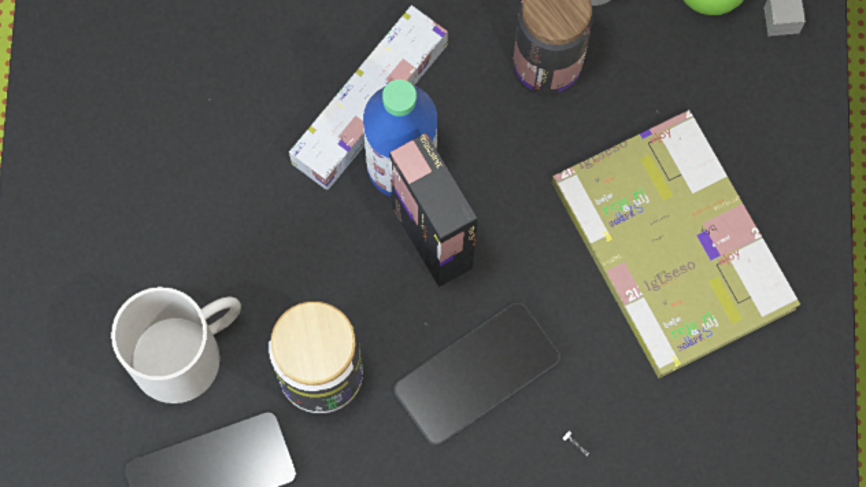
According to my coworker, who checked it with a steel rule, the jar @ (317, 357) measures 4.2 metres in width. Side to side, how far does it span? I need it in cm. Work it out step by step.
4.2 metres can't be right, so I'll go by the picture.
Distance ≈ 162.0 cm
Opposite edges: (276, 371), (358, 343)
Size in the image = √((358 - 276)² + (371 - 343)²) = 87 px
Focal length ≈ 1790 px
Actual size = distance · size in the image / focal length = 162.0 · 87 / 1790 = 7.9 cm
